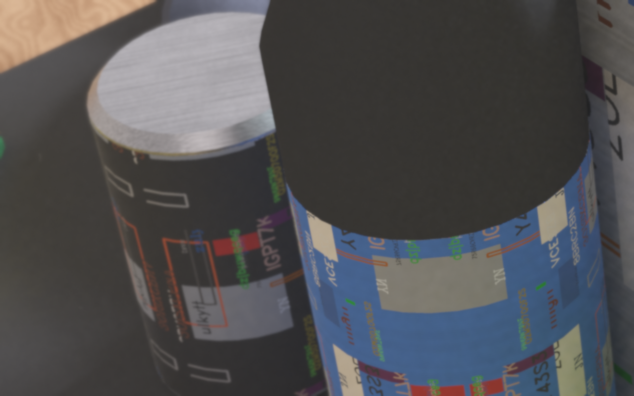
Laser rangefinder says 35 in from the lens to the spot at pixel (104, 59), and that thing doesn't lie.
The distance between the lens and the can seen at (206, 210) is 25 in.
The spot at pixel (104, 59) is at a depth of 35 in.
